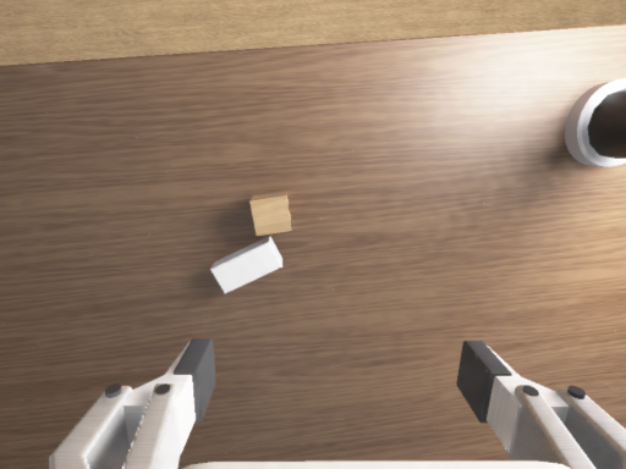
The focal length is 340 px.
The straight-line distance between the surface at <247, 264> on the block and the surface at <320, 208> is 0.102 metres.
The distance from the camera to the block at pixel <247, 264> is 0.363 metres.
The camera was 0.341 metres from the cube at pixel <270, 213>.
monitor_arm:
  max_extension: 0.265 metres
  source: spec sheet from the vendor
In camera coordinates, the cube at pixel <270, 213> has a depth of 0.341 metres.
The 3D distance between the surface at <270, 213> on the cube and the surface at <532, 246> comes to 0.319 metres.
